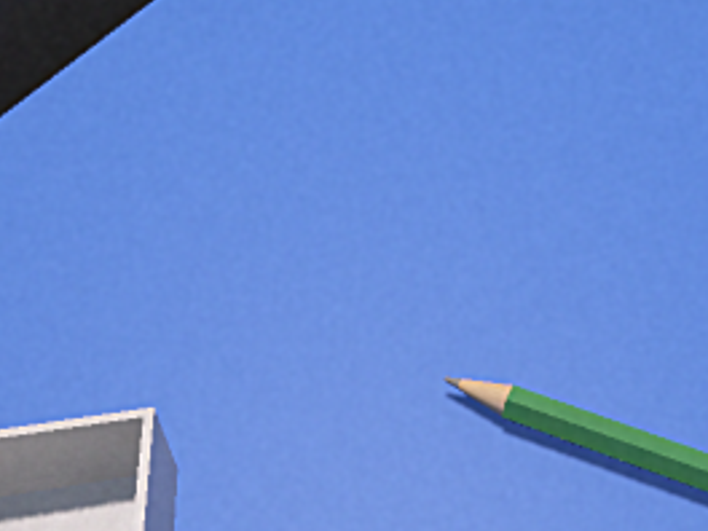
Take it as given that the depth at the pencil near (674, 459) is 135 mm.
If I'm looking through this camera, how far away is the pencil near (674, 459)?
135 mm.

